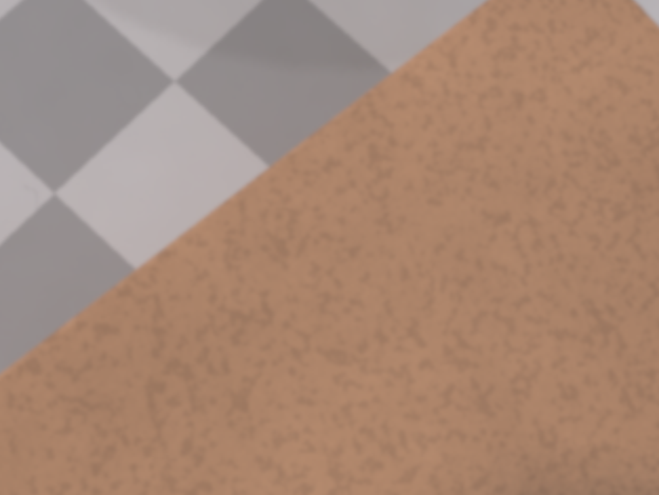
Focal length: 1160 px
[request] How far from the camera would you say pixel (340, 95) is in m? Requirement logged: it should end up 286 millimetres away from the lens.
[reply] 0.208
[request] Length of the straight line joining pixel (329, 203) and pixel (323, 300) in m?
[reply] 0.014
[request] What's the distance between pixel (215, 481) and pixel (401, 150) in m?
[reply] 0.052
